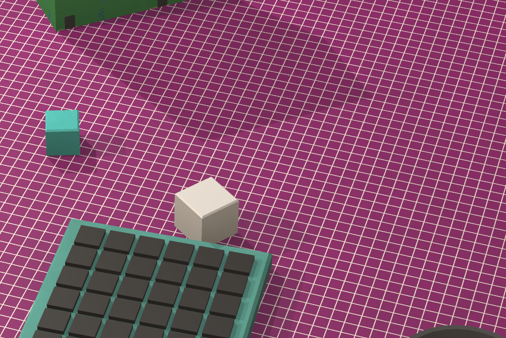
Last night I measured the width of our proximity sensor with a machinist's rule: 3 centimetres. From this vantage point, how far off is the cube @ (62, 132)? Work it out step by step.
Physical size ≈ 2.2 cm
Endpoints: (45, 133), (79, 132)
Apparent size = √((79 − 45)² + (133 − 132)²) = 34 px
Focal length ≈ 1760 px
Depth = focal length × physical size / apparent size = 1760 × 2.2 / 34 = 113.9 cm
